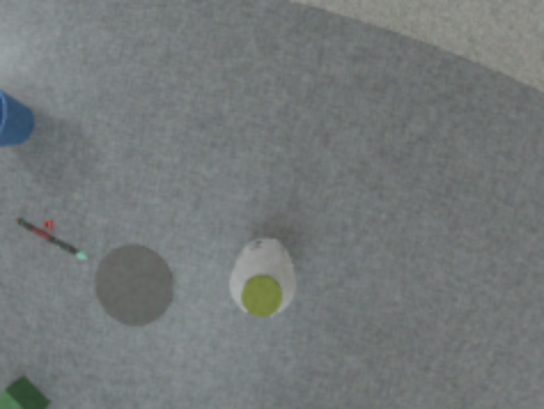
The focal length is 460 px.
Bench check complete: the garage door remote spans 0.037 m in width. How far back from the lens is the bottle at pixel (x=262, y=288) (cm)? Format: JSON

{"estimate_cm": 32.9}

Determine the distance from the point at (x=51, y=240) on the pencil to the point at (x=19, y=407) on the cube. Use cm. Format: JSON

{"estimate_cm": 20.1}

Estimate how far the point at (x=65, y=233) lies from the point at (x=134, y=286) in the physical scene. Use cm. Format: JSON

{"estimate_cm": 10.1}

